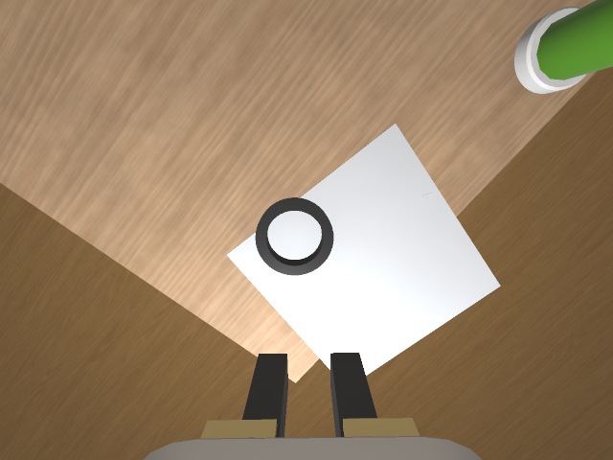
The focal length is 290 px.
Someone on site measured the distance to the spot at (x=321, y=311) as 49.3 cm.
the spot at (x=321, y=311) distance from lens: 49.3 cm
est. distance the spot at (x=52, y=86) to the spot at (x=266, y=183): 32 cm
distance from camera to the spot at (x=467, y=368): 181.2 cm
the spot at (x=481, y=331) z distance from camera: 175 cm
